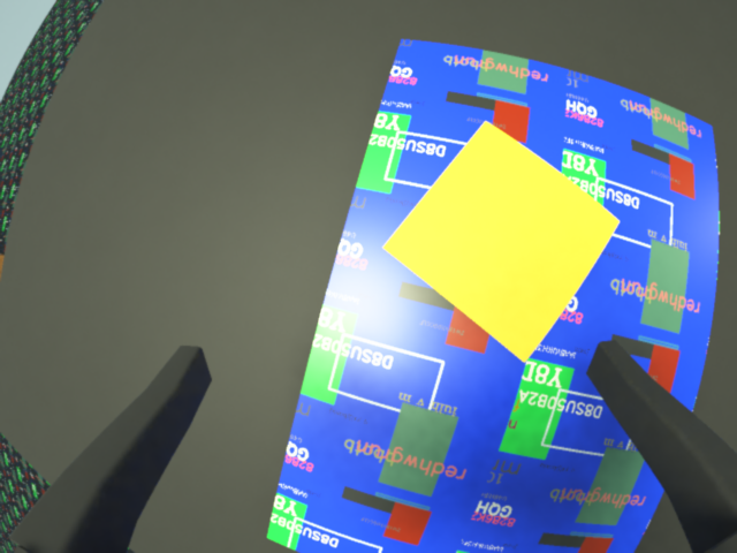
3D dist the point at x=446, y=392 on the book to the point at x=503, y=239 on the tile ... 6.1 centimeters
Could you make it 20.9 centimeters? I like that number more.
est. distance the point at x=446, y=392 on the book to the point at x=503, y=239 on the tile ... 6.1 centimeters
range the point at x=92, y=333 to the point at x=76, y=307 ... 2.7 centimeters
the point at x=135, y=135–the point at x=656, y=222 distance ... 29.5 centimeters
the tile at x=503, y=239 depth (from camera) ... 12.9 centimeters
